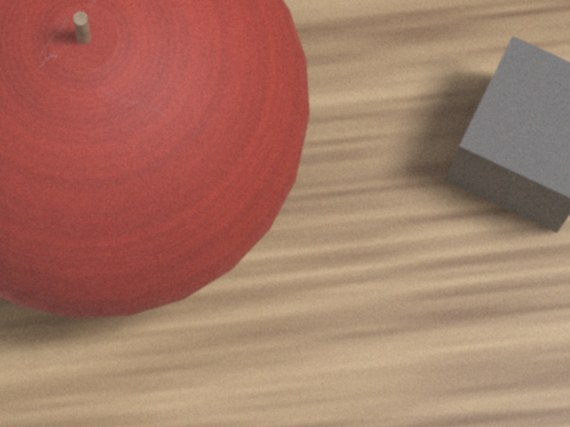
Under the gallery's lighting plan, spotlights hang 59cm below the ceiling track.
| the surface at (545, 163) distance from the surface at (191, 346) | 8cm |
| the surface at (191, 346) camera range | 43cm |
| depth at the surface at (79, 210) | 37cm |
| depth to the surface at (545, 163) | 42cm |
